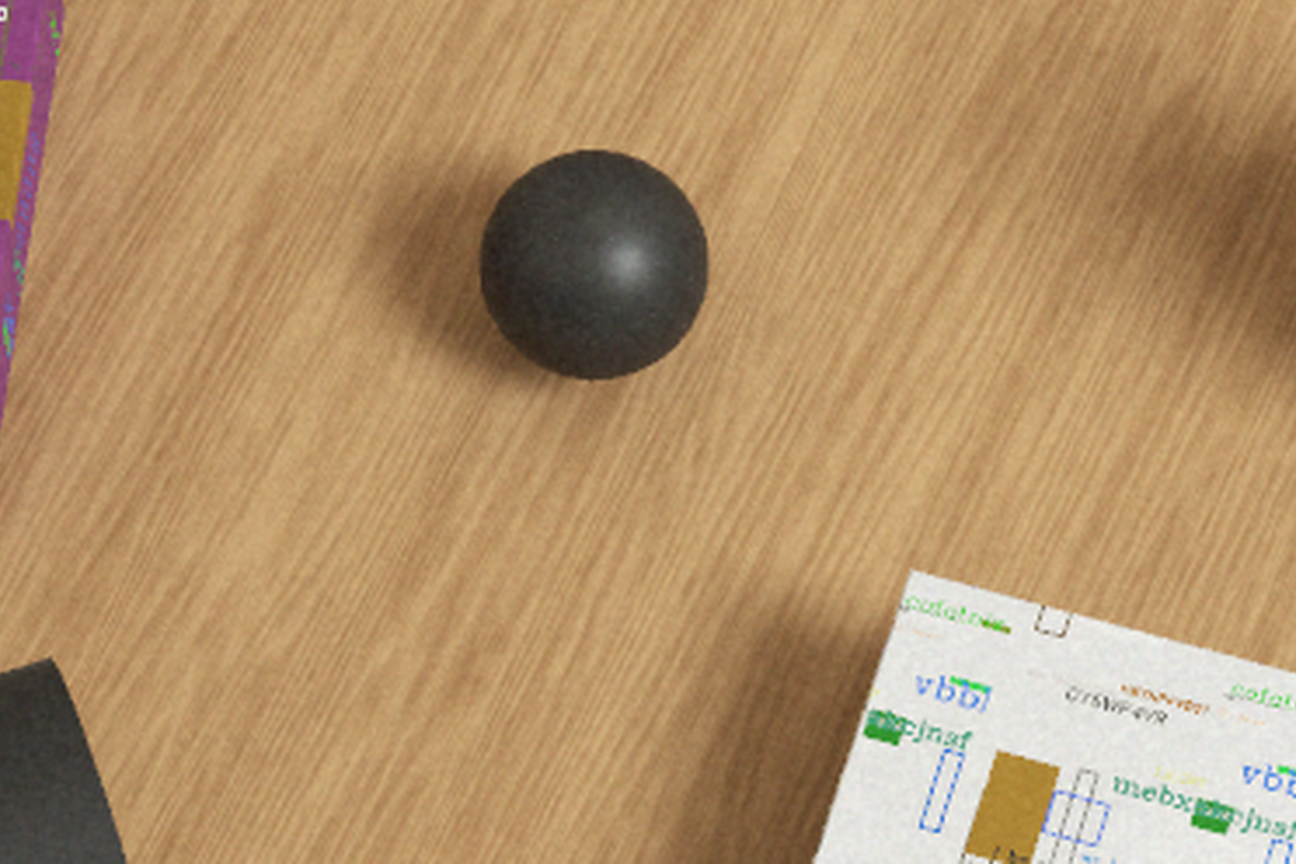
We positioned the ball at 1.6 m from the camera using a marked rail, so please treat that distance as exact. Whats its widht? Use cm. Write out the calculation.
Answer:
Distance from the camera = 160.0 cm, as given
Endpoints: (482, 264), (708, 264)
Size in pixels = 708 - 482 = 226 px
Focal length ≈ 7830 px
Actual size = distance from the camera × size in pixels / focal length = 160.0 × 226 / 7830 = 4.6 cm
